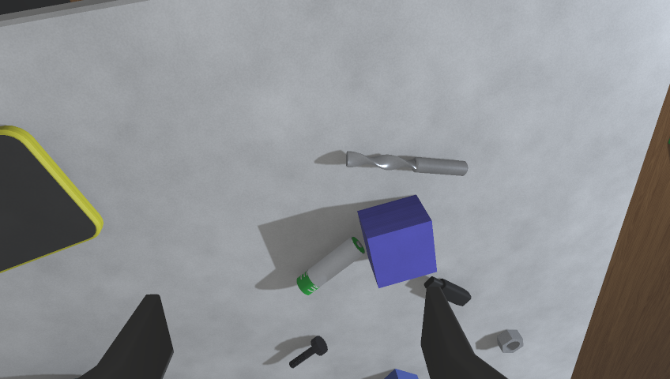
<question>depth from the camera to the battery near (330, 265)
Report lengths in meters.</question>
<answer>0.271</answer>
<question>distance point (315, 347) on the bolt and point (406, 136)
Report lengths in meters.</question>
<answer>0.179</answer>
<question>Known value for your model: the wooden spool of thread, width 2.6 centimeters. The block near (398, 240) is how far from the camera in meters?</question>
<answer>0.247</answer>
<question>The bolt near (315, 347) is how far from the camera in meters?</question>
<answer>0.317</answer>
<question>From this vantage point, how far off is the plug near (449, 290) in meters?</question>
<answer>0.311</answer>
